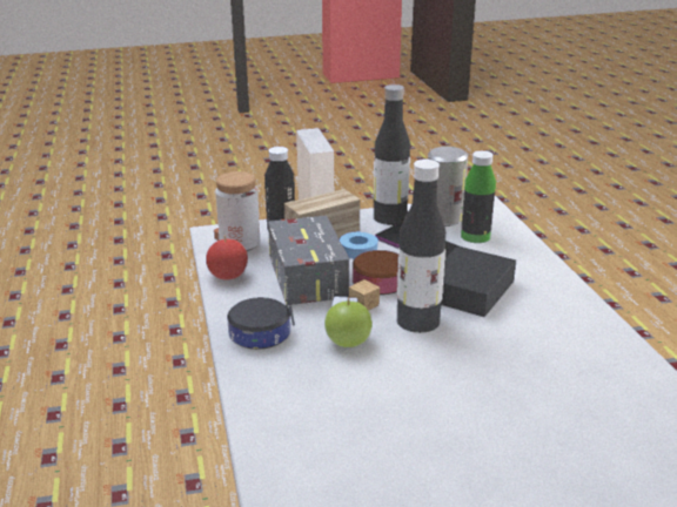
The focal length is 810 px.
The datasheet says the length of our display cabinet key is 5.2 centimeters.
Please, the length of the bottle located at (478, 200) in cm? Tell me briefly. Around 15 centimeters, longest side.
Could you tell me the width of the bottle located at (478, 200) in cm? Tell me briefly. 4.6 centimeters or so.
